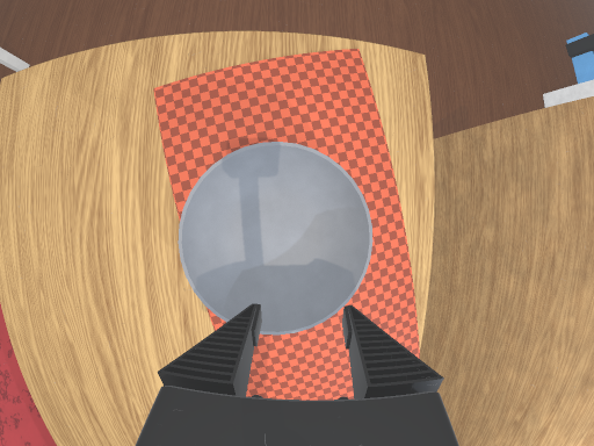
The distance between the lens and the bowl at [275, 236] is 0.26 m.
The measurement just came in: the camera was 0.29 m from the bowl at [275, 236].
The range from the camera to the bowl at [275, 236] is 0.29 m.
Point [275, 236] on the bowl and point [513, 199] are 0.59 m apart.
